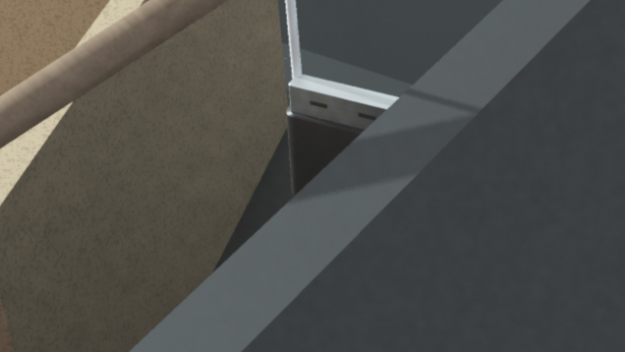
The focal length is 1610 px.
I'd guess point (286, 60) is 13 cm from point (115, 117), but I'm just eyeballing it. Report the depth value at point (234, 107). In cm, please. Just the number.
76.8

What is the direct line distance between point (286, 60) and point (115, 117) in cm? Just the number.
28.9

